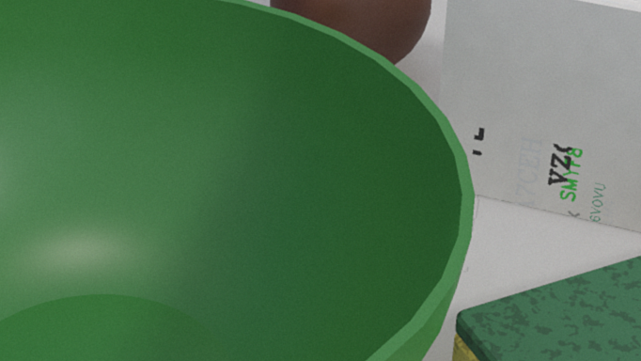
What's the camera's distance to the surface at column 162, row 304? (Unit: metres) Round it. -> Approx. 0.42 m.
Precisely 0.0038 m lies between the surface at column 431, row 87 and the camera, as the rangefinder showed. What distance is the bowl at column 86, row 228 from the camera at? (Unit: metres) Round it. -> Approx. 0.44 m.
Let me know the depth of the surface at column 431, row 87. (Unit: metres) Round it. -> About 0.53 m, going by the photo. Is 0.0038 m a typo?
